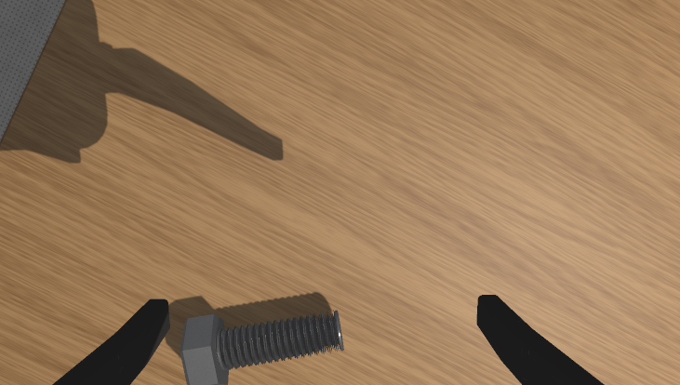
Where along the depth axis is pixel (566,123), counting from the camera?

25.1 cm, roughly.

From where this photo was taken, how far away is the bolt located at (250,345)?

That's 23.4 cm.

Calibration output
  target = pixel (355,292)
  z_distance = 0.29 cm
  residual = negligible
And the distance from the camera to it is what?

That 0.29 cm doesn't fit this picture. I'd estimate 25.7 cm.

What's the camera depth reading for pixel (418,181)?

Depth: 25.2 cm.

